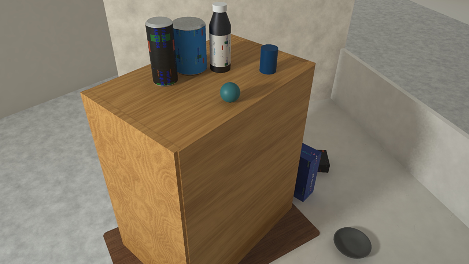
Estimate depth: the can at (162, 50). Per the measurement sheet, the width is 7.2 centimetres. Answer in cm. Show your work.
Physical size = 7.2 cm, as given
Edge pixels: (149, 53), (175, 50)
Apparent size = √((175 - 149)² + (53 - 50)²) = 26 px
Focal length ≈ 350 px
Distance from the camera = focal length × physical size / apparent size = 350 × 7.2 / 26 = 96.9 cm
